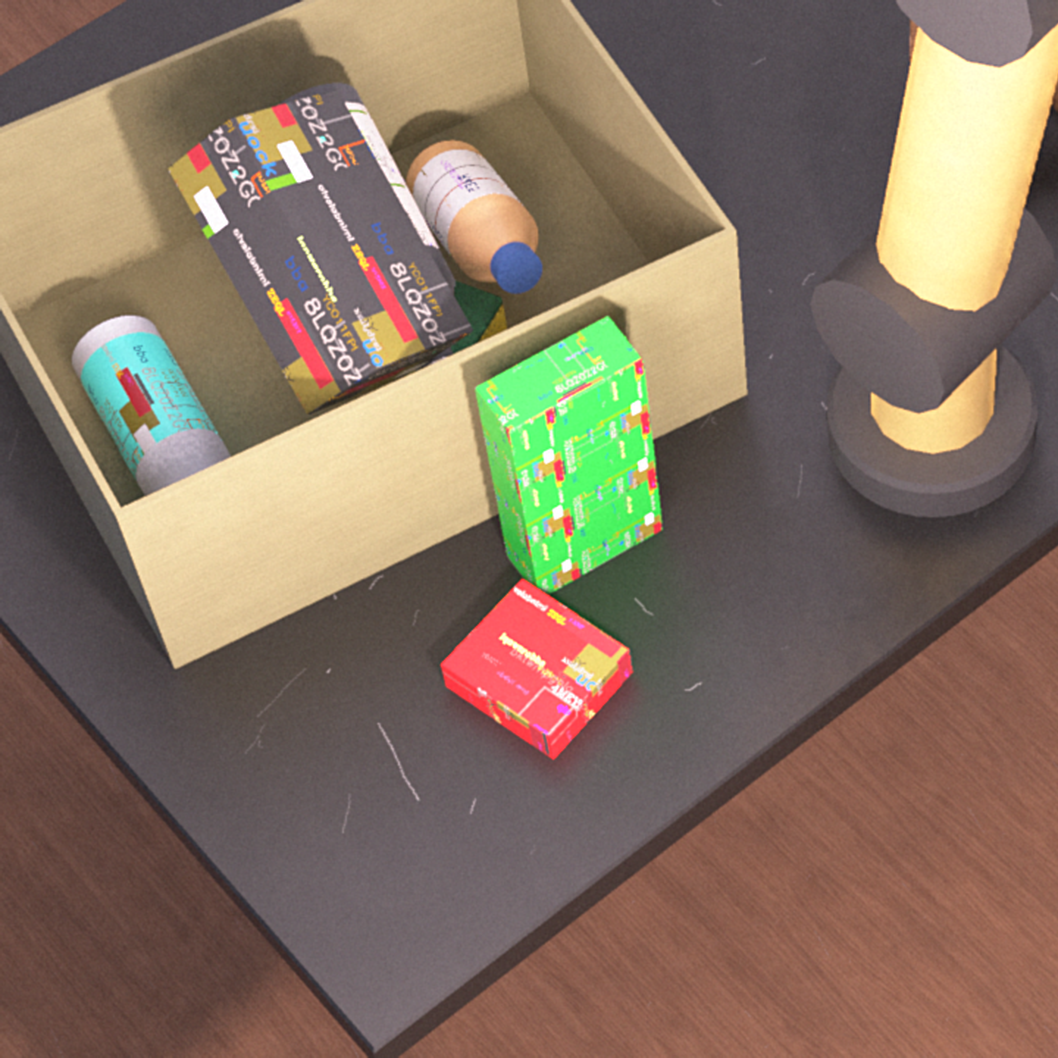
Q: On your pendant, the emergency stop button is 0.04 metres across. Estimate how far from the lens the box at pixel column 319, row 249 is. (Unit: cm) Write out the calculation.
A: True size ≈ 17.6 cm
Endpoints: (245, 115), (394, 380)
Size in pixels = sqrt((394 - 245)^2 + (380 - 115)^2) = 304 px
Focal length ≈ 3120 px
Depth = focal length * true size / size in pixels = 3120 * 17.6 / 304 = 180.6 cm
